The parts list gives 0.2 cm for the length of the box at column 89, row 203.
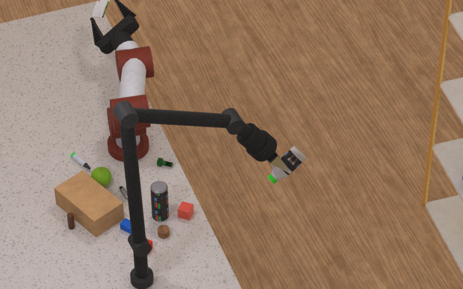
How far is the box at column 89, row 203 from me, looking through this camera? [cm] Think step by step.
0.2 cm can't be right, so I'll go by the picture.
Real size ≈ 21.1 cm
Opposite edges: (64, 182), (114, 224)
Size in the image = √((114 − 64)² + (224 − 182)²) = 65 px
Focal length ≈ 1500 px
Depth = focal length × real size / size in the image = 1500 × 21.1 / 65 = 486.9 cm
